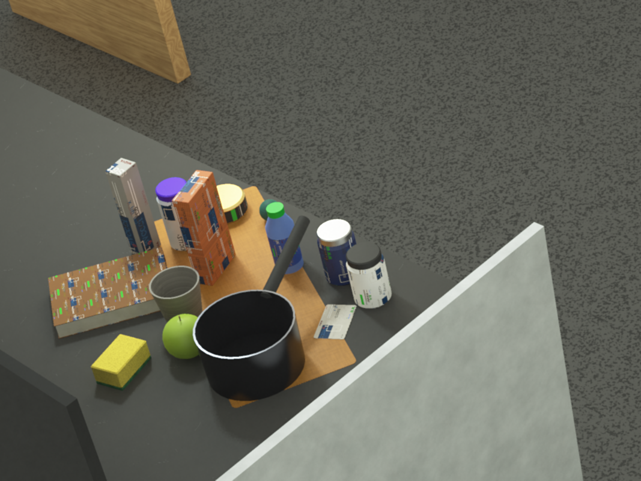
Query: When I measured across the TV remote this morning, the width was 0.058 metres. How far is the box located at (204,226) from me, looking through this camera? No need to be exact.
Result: 3.3 metres
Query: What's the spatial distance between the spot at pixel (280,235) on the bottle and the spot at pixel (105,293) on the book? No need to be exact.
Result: 0.3 metres
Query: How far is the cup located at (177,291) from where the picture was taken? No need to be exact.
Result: 3.3 metres
